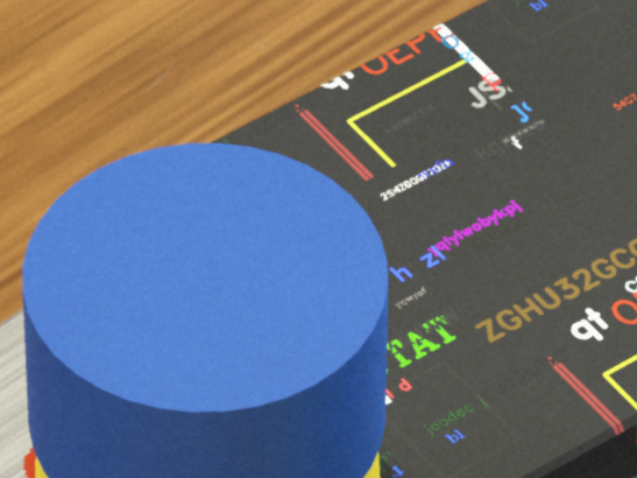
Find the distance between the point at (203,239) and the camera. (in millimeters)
518
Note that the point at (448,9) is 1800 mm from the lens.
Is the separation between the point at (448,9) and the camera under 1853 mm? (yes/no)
yes
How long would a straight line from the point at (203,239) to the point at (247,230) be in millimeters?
3
